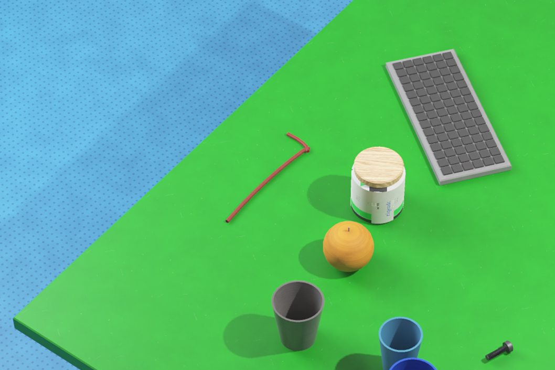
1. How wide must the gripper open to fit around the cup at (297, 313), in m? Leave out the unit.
0.07
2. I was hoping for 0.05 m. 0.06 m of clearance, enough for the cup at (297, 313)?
Nope
